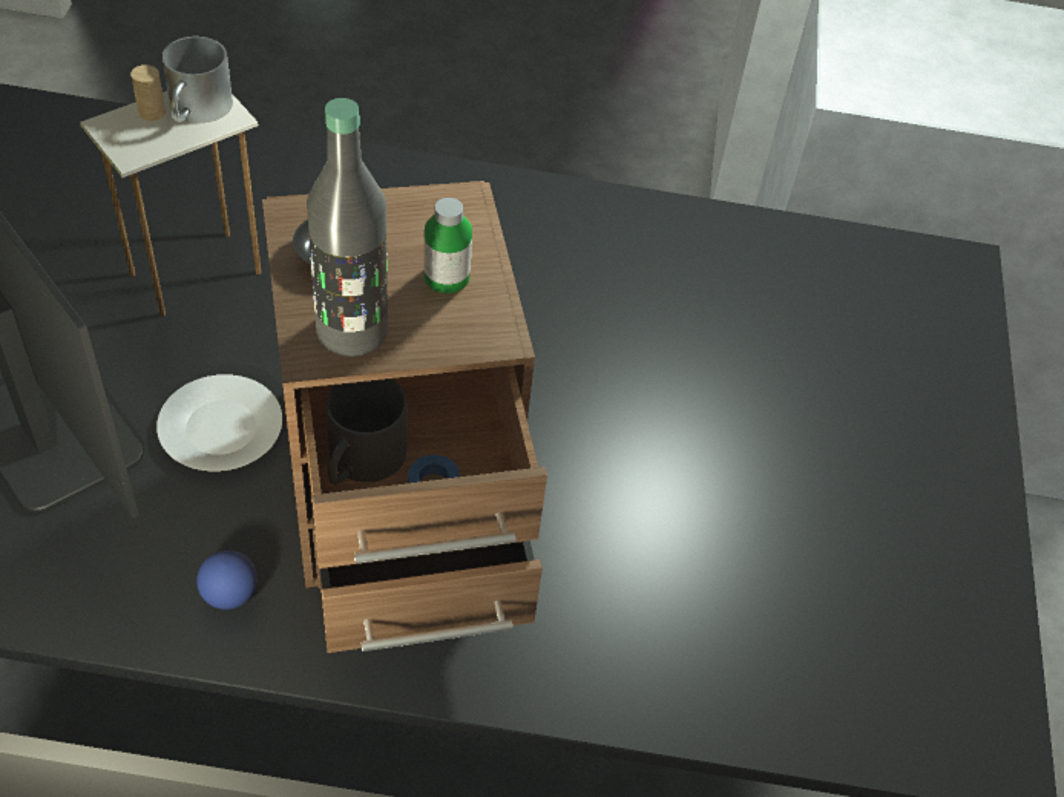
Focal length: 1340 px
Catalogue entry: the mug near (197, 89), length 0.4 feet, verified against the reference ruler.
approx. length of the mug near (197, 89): 0.4 feet
